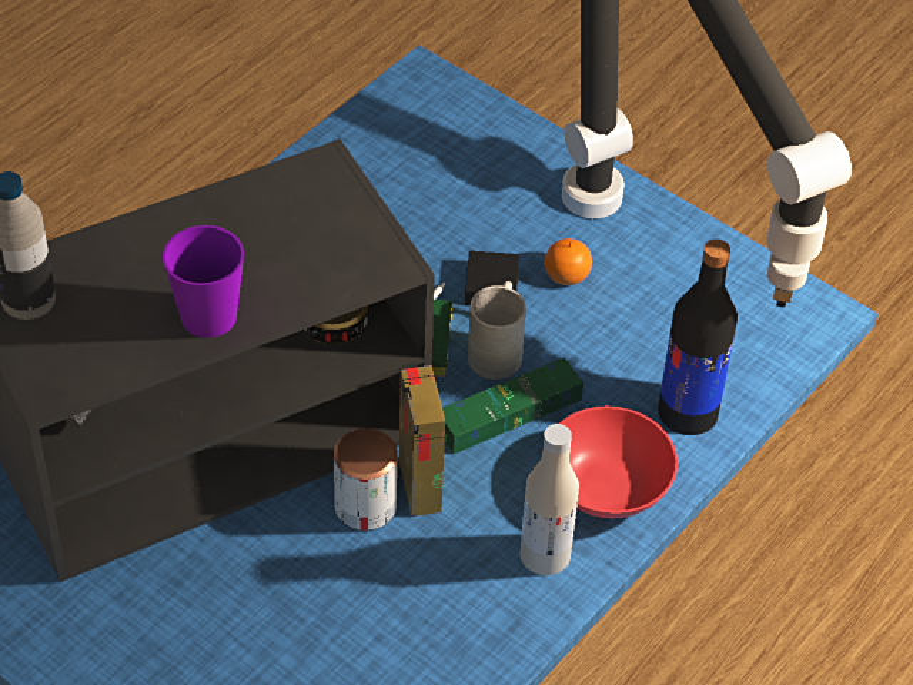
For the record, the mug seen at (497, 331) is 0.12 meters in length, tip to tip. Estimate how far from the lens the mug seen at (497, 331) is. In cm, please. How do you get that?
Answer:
Physical size = 12.0 cm (from the question)
Opposite edges: (494, 379), (499, 286)
Size in the image = sqrt((499 - 494)^2 + (379 - 286)^2) = 93 px
Focal length: about 2160 px
Distance from the camera = focal length * physical size / size in the image = 2160 * 12.0 / 93 = 278.7 cm
